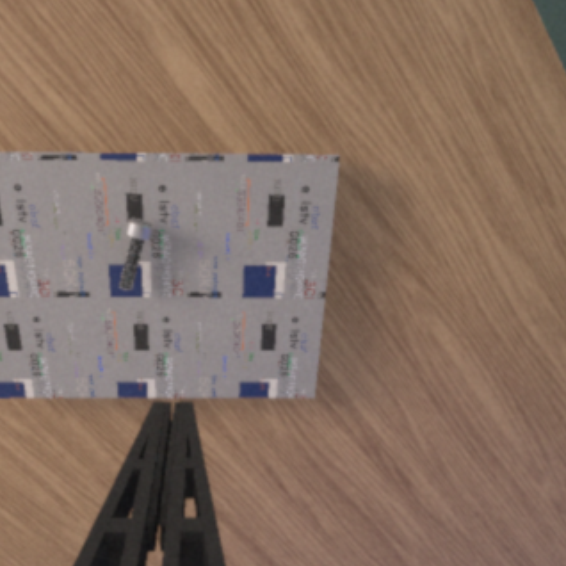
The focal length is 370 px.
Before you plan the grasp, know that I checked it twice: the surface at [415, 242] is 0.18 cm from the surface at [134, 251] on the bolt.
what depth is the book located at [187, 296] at Estimated at 0.22 m.
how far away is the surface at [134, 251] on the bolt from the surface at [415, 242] About 0.18 m, going by the photo. Is 0.18 cm a typo?
